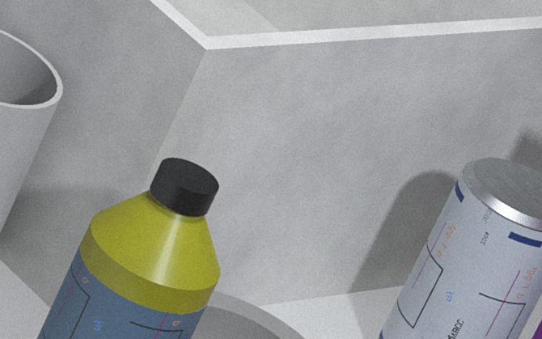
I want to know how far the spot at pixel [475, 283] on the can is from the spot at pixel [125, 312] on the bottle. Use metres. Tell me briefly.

Roughly 0.25 meters in a straight line.

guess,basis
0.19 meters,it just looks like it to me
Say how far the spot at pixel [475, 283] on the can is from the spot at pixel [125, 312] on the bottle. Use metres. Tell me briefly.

Roughly 0.25 meters.

